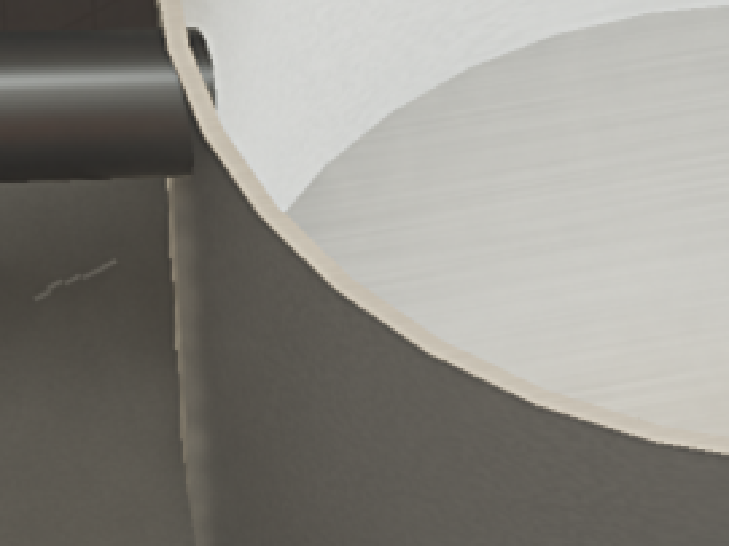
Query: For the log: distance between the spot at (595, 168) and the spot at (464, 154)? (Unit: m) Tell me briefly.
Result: 0.022 m or so.
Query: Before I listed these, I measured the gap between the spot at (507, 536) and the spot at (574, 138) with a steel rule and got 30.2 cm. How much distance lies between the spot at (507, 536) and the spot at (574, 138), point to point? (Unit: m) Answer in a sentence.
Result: You said it's 0.302 m.
